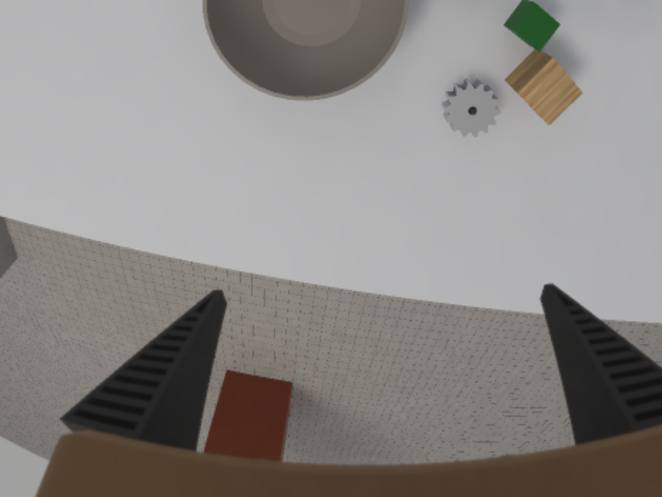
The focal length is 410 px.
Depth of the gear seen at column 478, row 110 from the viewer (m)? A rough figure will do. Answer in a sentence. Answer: I'd estimate 0.28m.
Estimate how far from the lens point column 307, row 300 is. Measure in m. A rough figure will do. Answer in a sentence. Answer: Its depth is about 1.37m.
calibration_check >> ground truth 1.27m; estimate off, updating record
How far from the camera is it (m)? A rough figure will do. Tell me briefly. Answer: Based on your figure, 1.27m.
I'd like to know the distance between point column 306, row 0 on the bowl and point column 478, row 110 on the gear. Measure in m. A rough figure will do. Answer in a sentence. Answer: I get 0.14m.
